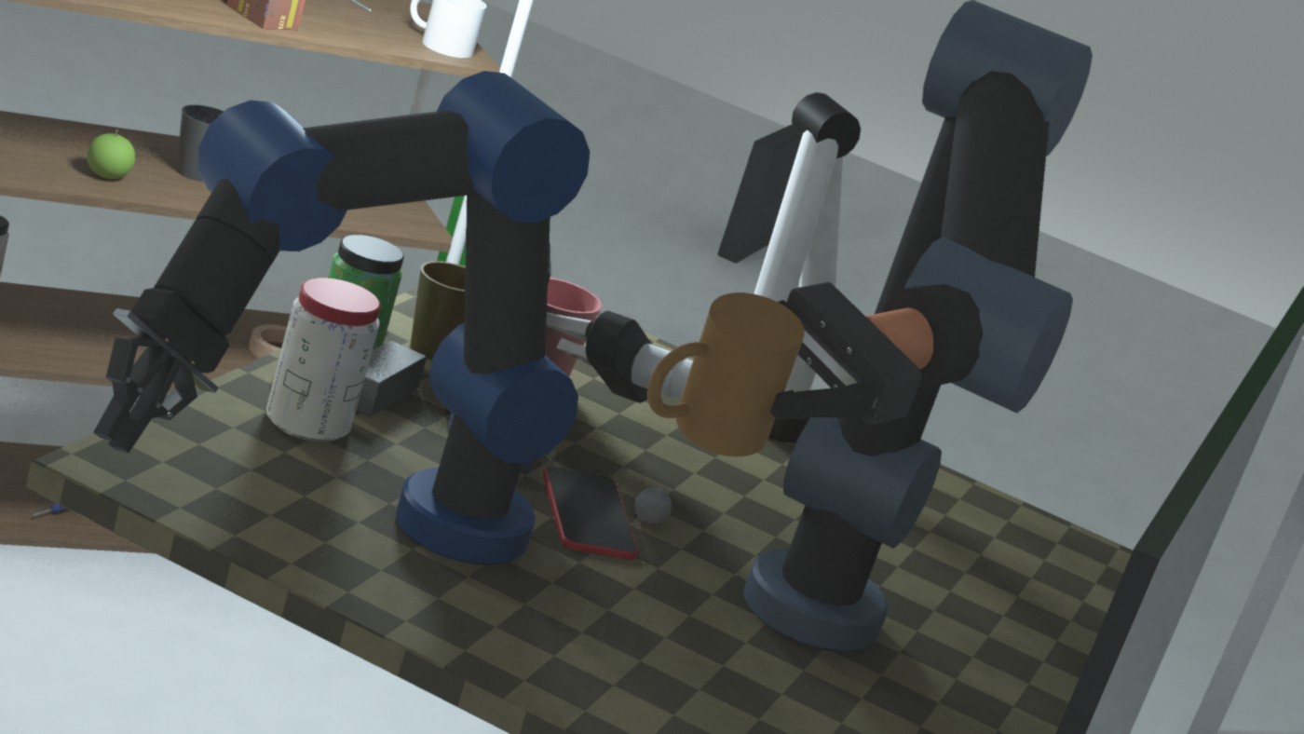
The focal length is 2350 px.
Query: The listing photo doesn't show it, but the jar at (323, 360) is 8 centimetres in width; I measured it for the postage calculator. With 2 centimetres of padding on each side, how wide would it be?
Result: 12 centimetres
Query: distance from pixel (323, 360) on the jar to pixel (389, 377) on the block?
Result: 14 centimetres
